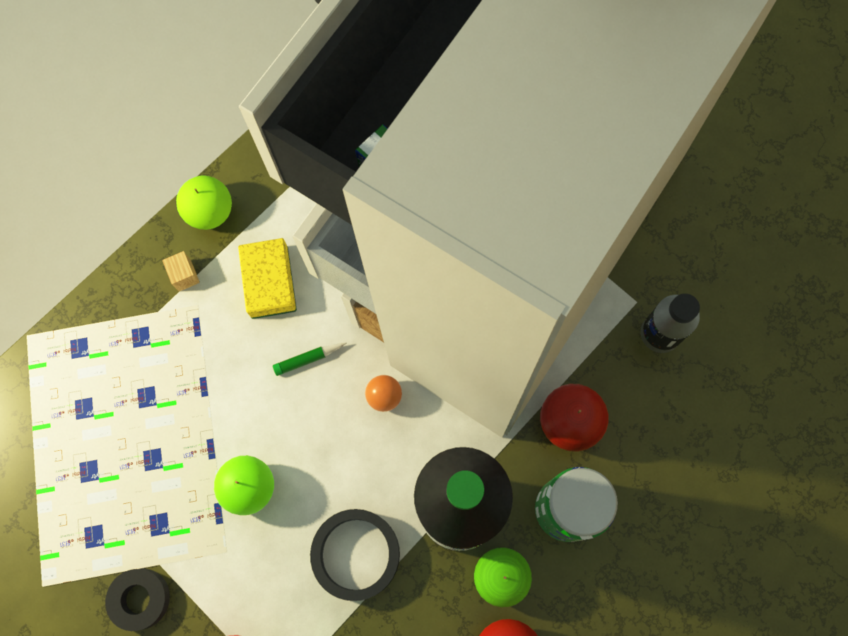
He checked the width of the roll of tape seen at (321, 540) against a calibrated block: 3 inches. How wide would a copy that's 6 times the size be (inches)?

18 inches

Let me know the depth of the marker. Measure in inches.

Approximately 32 inches

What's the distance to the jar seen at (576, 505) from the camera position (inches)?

Approximately 26.9 inches

